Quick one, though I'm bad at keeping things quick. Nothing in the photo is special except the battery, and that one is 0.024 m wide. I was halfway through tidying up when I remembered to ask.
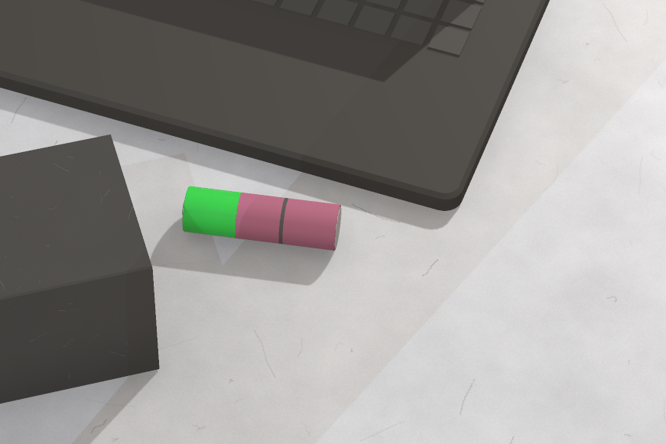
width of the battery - 0.024 m.
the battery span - 0.083 m.
